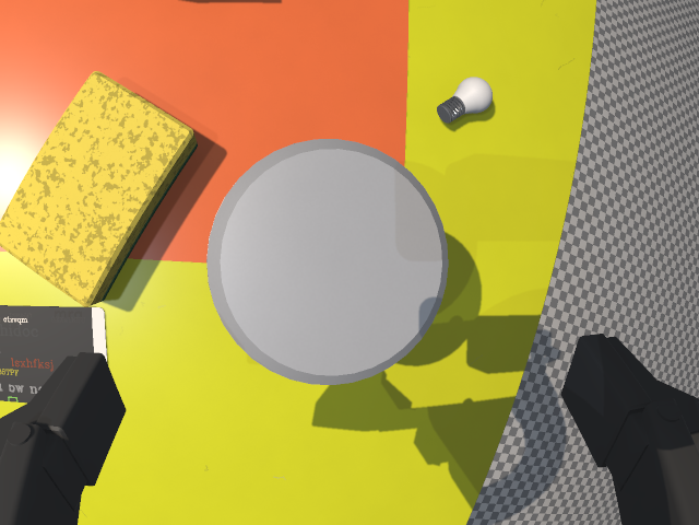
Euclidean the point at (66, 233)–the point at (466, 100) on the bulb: 21.8 cm
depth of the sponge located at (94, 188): 18.9 cm
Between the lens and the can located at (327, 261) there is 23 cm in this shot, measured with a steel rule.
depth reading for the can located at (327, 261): 23 cm
